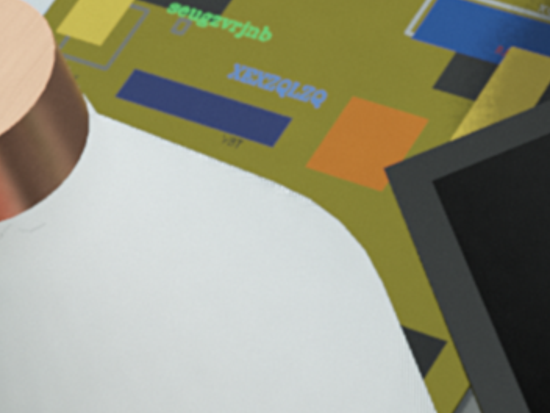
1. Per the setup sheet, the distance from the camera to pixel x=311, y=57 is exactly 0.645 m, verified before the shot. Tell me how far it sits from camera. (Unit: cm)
64.5 centimetres
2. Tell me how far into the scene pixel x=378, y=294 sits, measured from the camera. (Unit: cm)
around 40 centimetres
